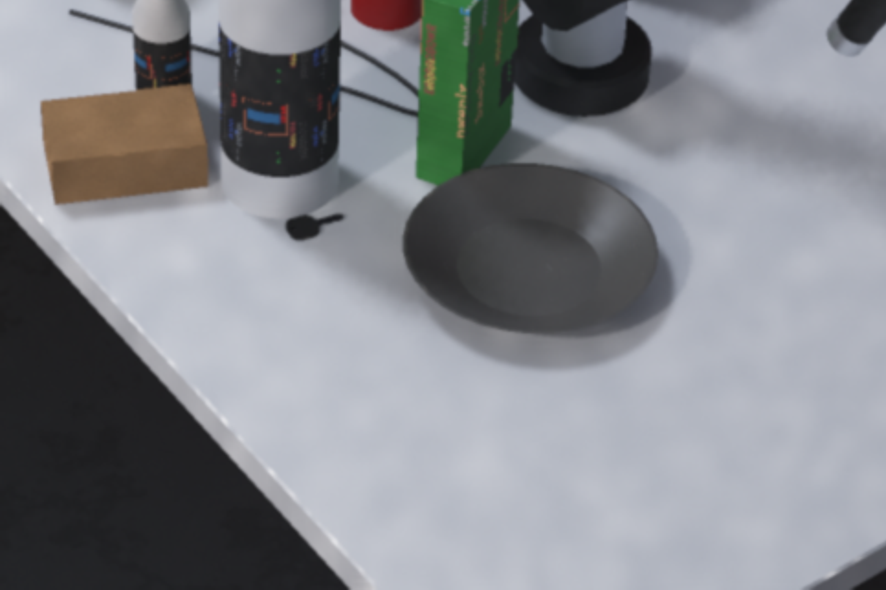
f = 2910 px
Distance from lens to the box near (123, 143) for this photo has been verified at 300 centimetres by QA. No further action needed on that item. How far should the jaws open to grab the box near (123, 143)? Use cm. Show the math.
Distance = 300.0 cm (as stated)
Endpoints: (118, 91), (130, 195)
Span in pixels = sqrt((130 - 118)**2 + (195 - 91)**2) = 105 px
True span = distance * span in pixels / focal length = 300.0 * 105 / 2910 = 10.8 cm
